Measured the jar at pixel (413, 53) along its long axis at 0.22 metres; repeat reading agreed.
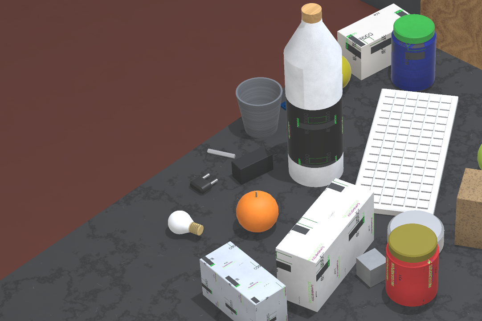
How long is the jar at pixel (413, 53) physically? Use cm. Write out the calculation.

Real size = 22.0 cm (as stated)
Answer: 22.0 cm
